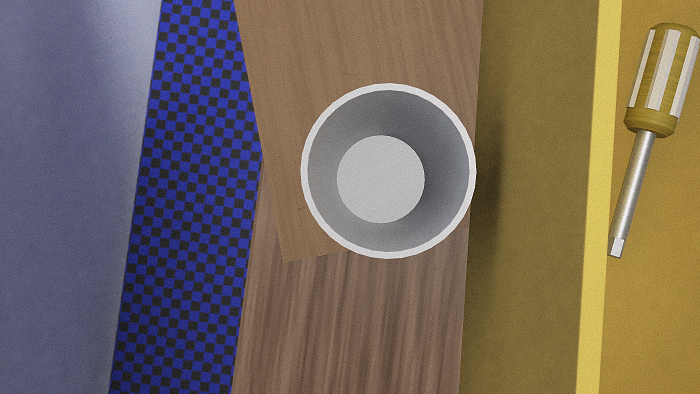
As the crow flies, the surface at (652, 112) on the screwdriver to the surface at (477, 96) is 9.1 centimeters.
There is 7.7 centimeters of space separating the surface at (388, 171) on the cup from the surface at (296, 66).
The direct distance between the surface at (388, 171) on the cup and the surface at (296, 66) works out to 7.7 centimeters.
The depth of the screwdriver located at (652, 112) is 41.9 centimeters.
